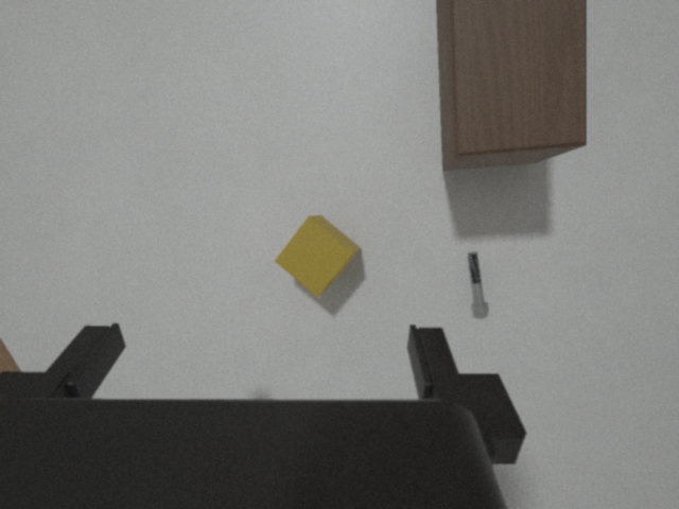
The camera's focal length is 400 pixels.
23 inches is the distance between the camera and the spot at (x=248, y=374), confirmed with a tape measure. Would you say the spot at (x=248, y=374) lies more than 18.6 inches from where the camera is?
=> yes
